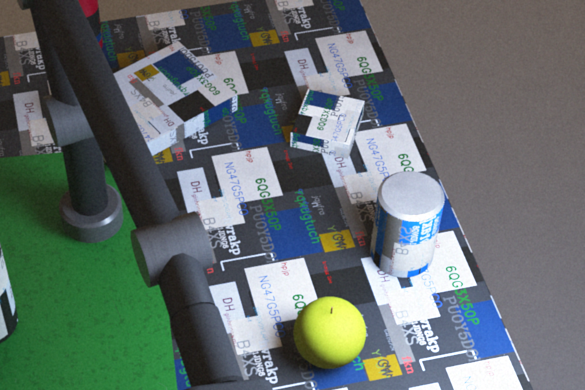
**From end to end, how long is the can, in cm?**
13 centimeters

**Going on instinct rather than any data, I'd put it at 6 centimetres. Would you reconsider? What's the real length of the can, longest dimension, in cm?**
13 centimeters

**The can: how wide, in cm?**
7 centimeters

